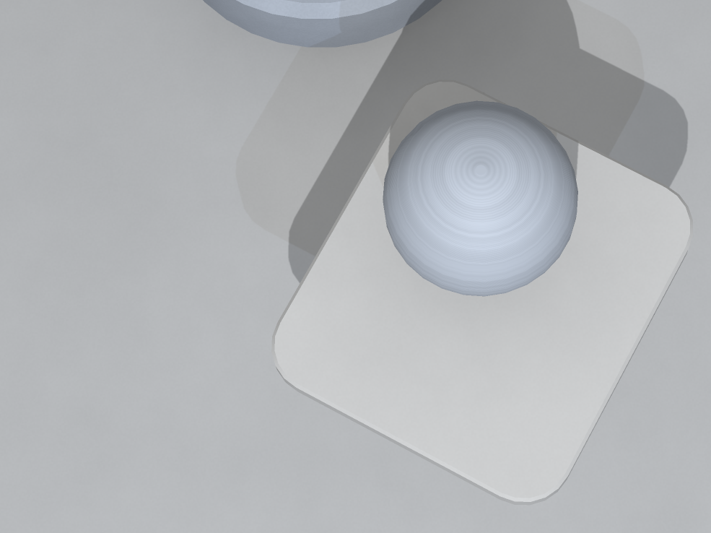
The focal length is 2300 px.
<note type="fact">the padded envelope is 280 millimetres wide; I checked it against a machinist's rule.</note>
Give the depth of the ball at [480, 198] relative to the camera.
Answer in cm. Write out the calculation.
Physical size ~ 5.5 cm
Edges: (385, 213), (576, 183)
Size in pixels = sqrt((576 - 385)**2 + (213 - 183)**2) = 193 px
Depth = focal length * physical size / size in pixels = 2300 * 5.5 / 193 = 65.5 cm
